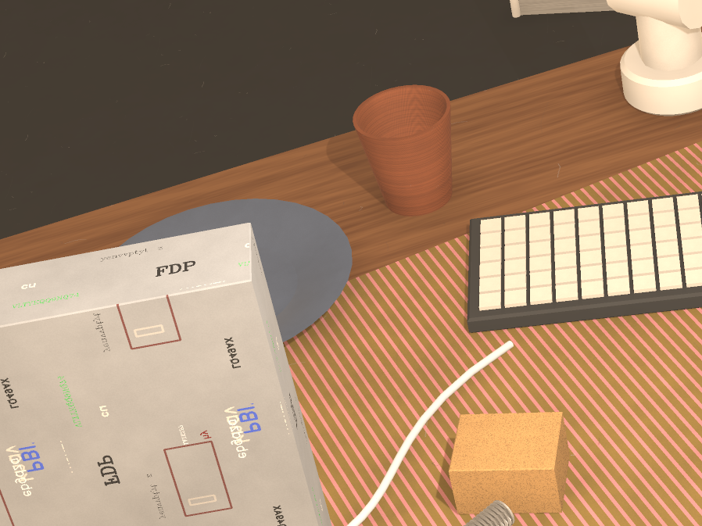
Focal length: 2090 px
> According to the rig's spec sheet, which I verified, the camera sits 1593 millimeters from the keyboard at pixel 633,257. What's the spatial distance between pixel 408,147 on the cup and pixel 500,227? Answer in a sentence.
The segment joining pixel 408,147 on the cup and pixel 500,227 has a length of 98 millimeters.
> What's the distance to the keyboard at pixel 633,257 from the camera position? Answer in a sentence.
The z-distance from the camera to the keyboard at pixel 633,257 is 1593 millimeters.
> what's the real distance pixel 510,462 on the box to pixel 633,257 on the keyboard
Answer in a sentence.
The direct distance between pixel 510,462 on the box and pixel 633,257 on the keyboard works out to 262 millimeters.
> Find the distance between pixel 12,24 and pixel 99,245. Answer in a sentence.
The segment joining pixel 12,24 and pixel 99,245 has a length of 1834 millimeters.
